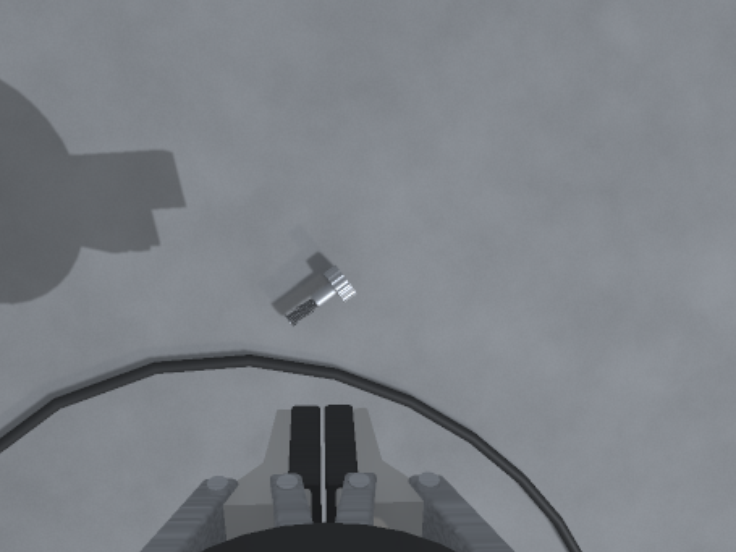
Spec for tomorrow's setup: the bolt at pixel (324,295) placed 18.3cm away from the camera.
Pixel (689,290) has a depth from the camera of 30.3cm.
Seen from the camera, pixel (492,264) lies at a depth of 28.8cm.
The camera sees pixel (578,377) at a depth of 29.9cm.
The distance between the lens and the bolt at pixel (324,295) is 26.8cm.
